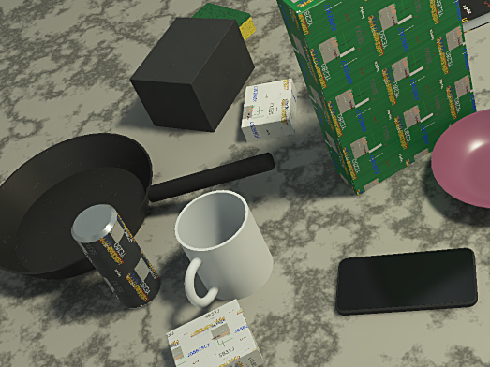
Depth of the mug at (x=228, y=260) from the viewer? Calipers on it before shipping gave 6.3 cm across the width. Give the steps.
Physical size = 6.3 cm (your figure)
Edges: (187, 253), (263, 237)
Apparent size = √((263 − 187)² + (253 − 237)²) = 78 px
Focal length ≈ 810 px
Distance = focal length × physical size ÷ apparent size = 810 × 6.3 ÷ 78 = 65.4 cm
